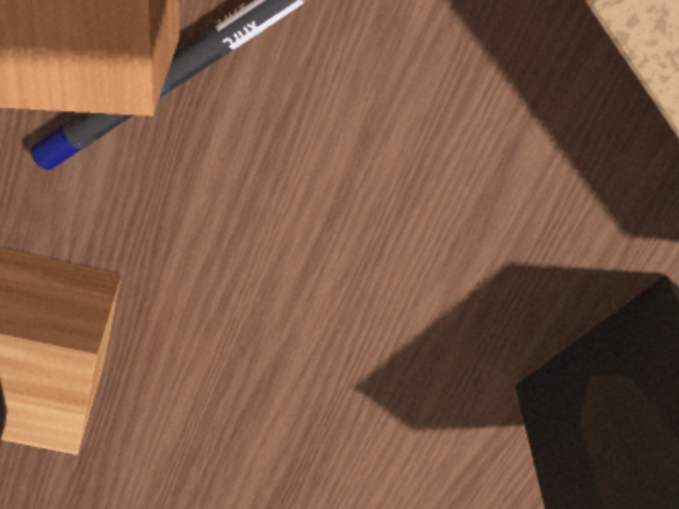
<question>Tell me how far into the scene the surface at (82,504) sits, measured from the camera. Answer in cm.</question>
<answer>approximately 36.9 centimeters</answer>
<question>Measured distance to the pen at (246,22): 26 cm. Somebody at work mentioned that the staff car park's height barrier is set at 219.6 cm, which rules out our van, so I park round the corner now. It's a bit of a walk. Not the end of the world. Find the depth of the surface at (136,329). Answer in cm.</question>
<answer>approximately 32.7 centimeters</answer>
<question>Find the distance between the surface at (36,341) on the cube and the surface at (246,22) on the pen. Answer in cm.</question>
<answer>approximately 10.7 centimeters</answer>
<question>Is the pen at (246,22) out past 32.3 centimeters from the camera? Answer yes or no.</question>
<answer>no</answer>
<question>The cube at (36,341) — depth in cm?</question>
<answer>approximately 27.8 centimeters</answer>
